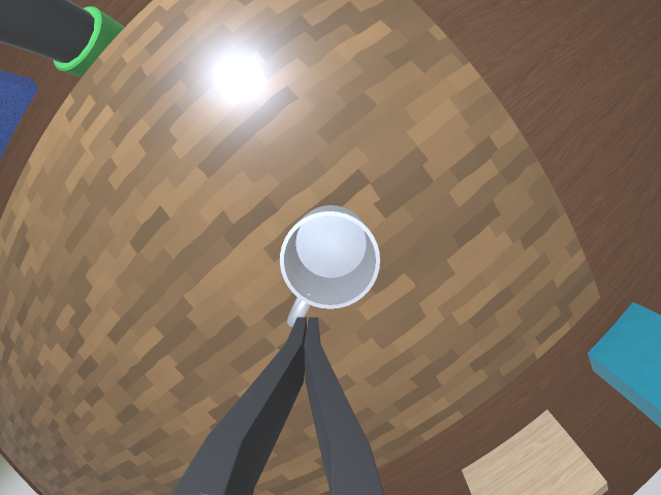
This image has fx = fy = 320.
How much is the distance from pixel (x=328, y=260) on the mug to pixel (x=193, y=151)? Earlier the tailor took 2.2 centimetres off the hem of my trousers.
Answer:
around 17.3 centimetres
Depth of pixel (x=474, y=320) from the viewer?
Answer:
around 31.6 centimetres
